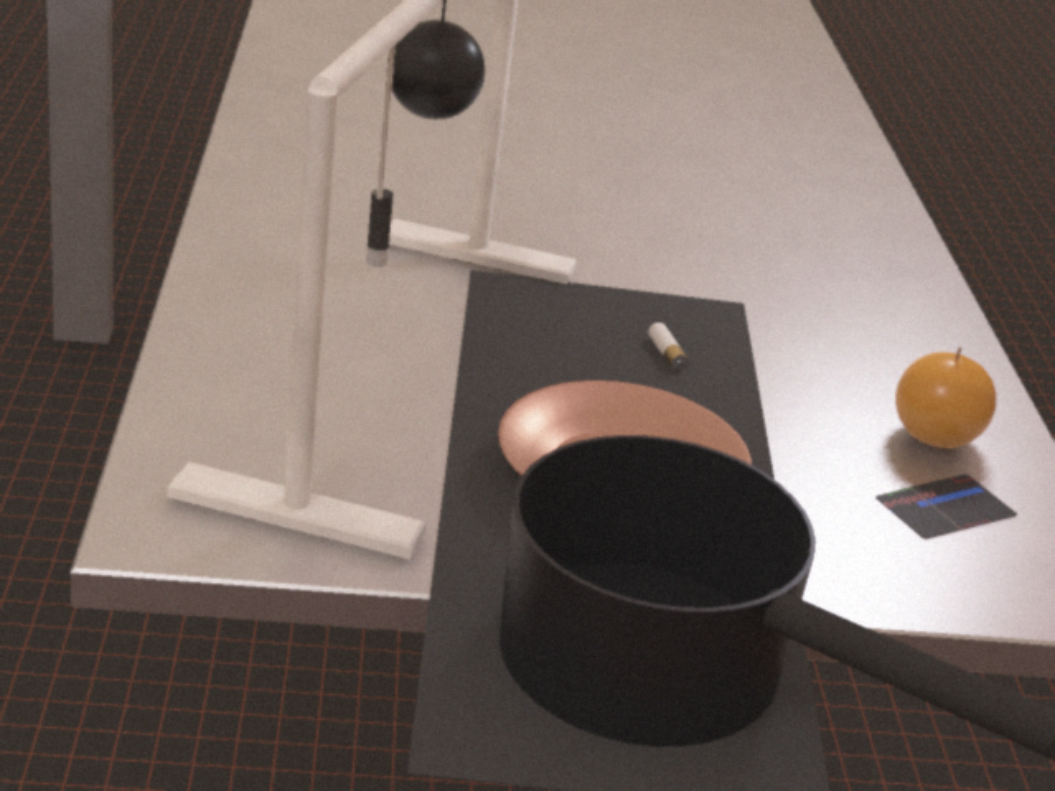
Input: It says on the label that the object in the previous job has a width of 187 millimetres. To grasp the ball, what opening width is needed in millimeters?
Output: ~59 millimetres
